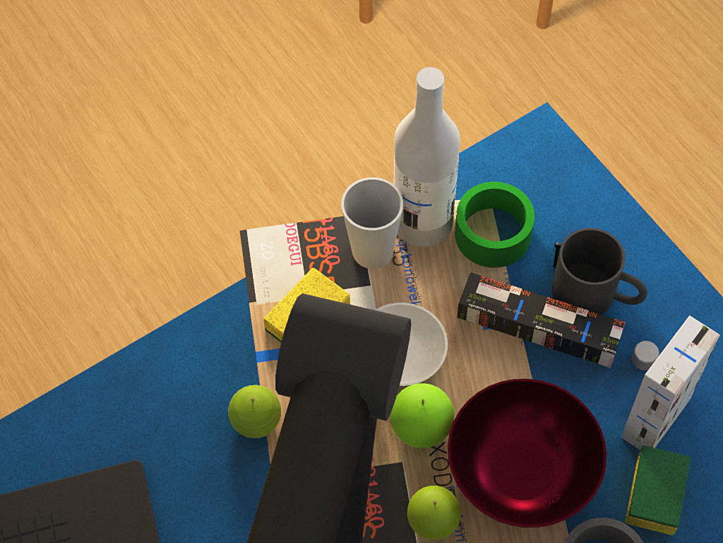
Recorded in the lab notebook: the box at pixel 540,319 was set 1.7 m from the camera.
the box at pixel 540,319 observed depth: 1.7 m
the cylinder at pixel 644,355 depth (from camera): 1.7 m
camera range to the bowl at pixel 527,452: 1.7 m
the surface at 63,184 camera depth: 2.9 m
